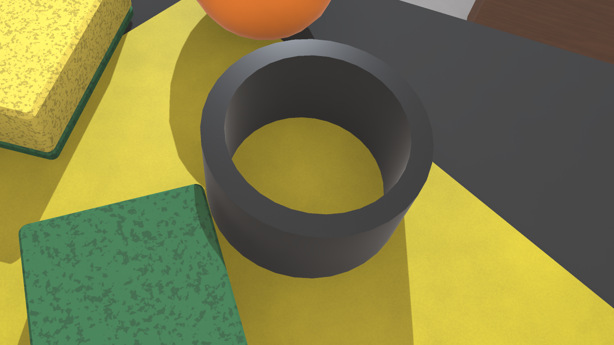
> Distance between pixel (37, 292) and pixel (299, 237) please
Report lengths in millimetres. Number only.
93
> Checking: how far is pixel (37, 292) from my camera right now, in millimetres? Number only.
189
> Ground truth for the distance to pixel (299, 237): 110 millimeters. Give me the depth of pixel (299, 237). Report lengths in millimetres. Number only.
110
